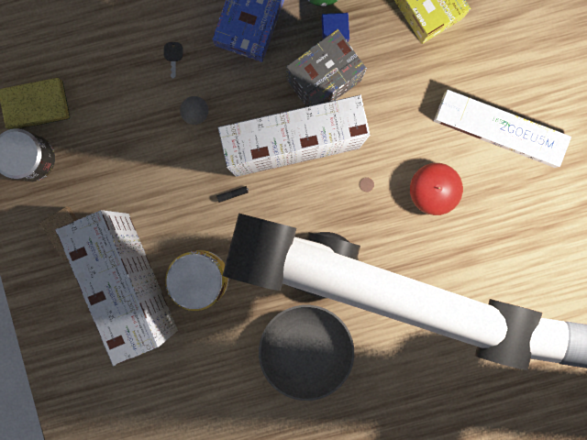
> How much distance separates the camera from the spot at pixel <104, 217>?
1.75 m
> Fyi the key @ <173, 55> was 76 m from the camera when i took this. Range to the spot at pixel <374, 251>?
2.04 m
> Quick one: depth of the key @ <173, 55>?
That 76 m doesn't fit this picture. I'd estimate 2.04 m.
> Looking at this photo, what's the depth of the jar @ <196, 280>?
1.89 m
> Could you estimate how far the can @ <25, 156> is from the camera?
1.92 m
